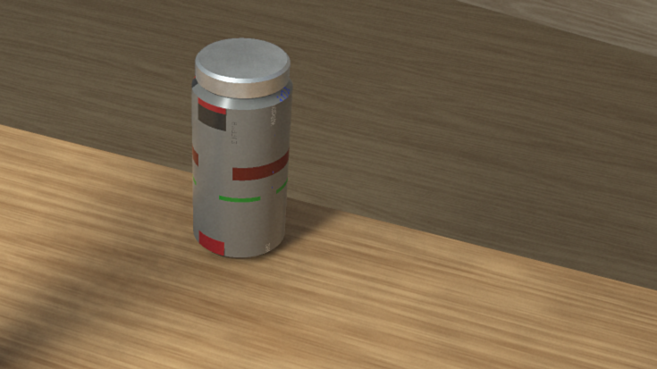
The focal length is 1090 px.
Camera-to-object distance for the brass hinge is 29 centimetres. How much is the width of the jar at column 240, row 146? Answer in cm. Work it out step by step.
Depth ≈ 75.3 cm
Opposite edges: (192, 148), (289, 148)
Size in the image = 289 - 192 = 97 px
Real size = depth * size in the image / focal length = 75.3 * 97 / 1090 = 6.7 cm
